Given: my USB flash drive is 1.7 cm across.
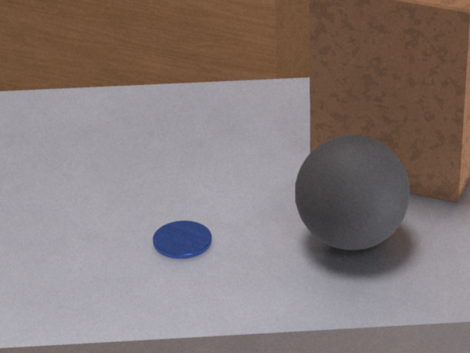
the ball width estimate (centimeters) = 4.2
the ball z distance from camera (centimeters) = 55.9
